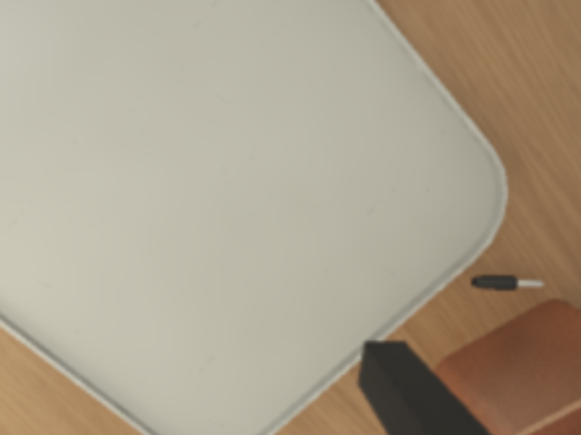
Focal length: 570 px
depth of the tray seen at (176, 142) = 29.4 cm
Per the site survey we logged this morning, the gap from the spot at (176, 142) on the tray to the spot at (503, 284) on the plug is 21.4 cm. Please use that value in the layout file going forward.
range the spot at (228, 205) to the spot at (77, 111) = 9.7 cm
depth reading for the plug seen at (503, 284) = 37.5 cm
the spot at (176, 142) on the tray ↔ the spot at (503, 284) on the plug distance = 21.4 cm
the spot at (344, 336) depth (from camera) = 36.3 cm
